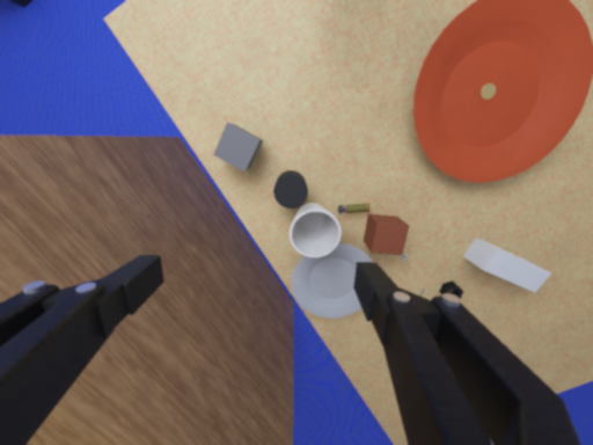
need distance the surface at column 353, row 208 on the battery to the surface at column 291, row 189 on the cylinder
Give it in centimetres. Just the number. 11.4
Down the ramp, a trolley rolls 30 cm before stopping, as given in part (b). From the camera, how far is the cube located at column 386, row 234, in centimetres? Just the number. 38.3
